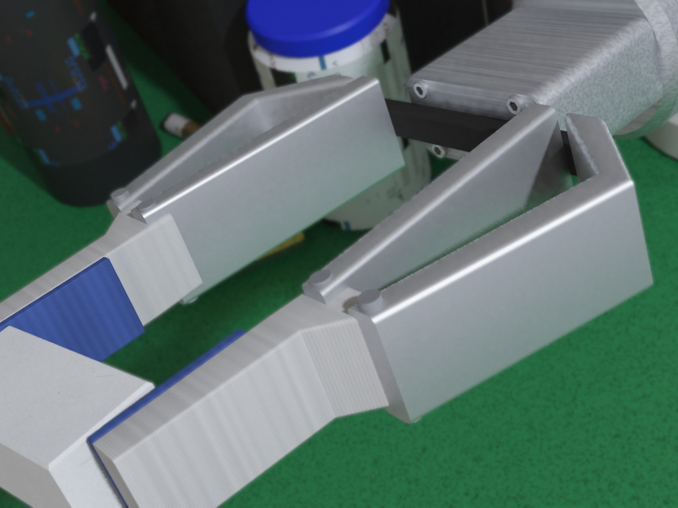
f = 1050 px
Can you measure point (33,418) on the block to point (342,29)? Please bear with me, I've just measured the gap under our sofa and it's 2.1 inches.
Approx. 15.2 inches.
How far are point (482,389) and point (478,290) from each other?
Approx. 14.8 inches.
